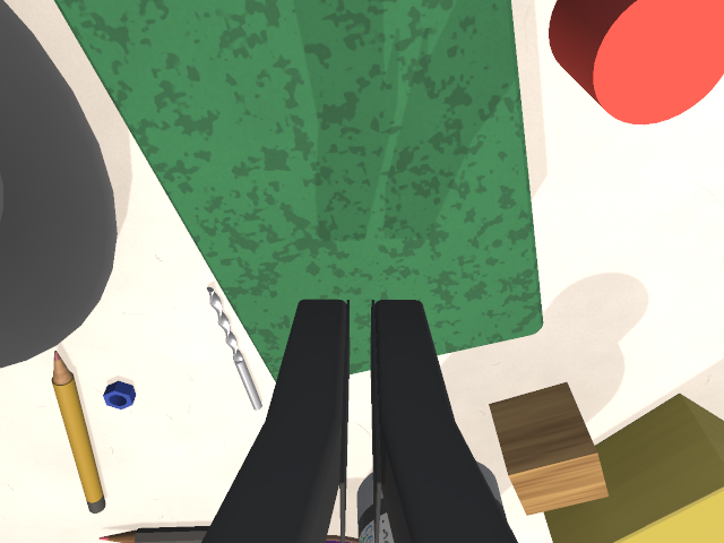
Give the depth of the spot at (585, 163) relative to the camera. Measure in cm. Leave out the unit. 15.8
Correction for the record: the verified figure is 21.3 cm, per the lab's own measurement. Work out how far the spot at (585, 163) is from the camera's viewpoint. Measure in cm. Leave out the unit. 21.3
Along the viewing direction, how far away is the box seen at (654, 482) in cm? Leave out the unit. 29.1
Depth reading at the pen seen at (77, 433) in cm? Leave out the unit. 29
